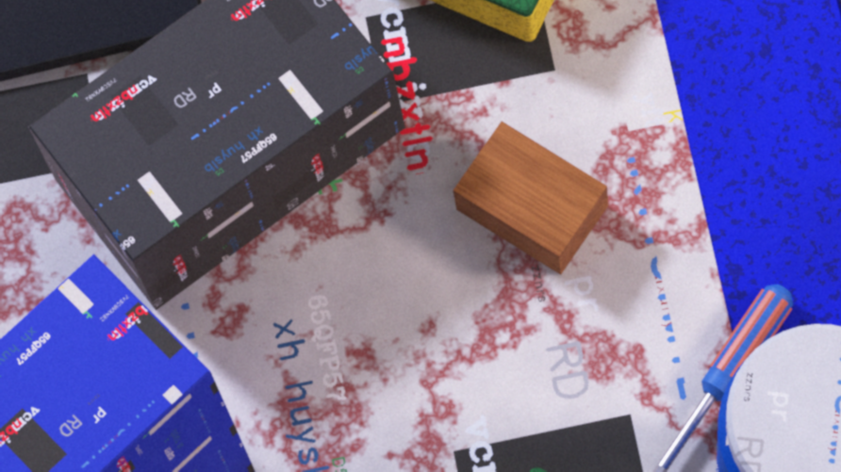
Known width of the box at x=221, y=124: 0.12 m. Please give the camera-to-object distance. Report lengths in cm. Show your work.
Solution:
Physical size: about 12.0 cm (as stated)
Opposite edges: (88, 221), (355, 25)
Size in pixels = sqrt((355 - 88)^2 + (221 - 25)^2) = 331 px
Focal length: about 3830 px
Distance = focal length * physical size / size in pixels = 3830 * 12.0 / 331 = 138.9 cm
